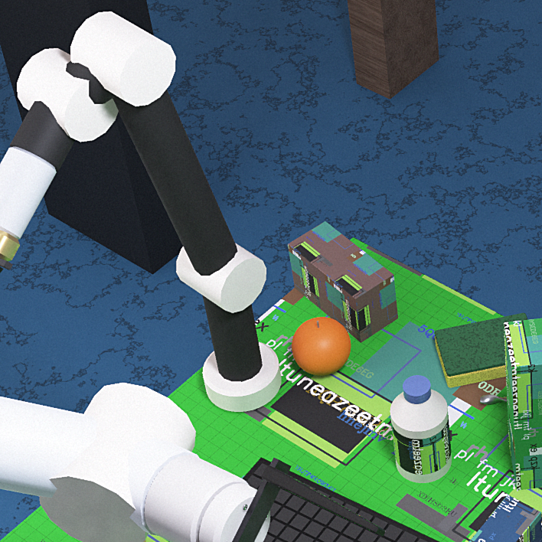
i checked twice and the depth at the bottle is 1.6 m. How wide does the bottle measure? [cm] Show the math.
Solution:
Distance ~ 160.0 cm (given)
Edges: (392, 431), (449, 426)
Size in the image = sqrt((449 - 392)**2 + (431 - 426)**2) = 57 px
Focal length ~ 1710 px
True size = distance * size in the image / focal length = 160.0 * 57 / 1710 = 5.3 cm
